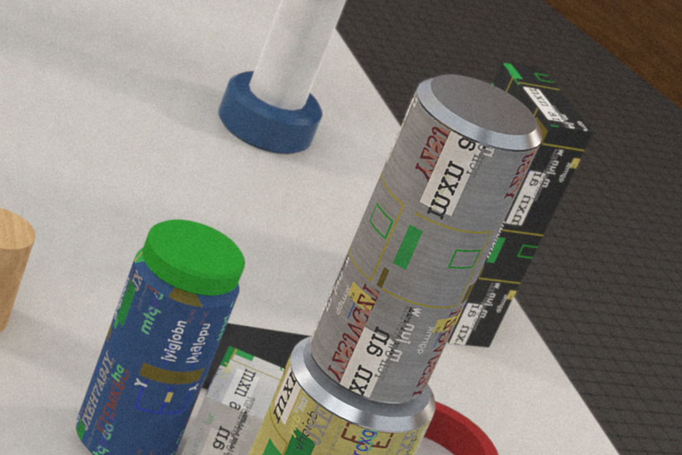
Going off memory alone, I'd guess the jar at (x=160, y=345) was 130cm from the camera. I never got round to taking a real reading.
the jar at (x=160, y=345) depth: 106.5cm
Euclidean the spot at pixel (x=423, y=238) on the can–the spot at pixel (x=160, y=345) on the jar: 36.7cm
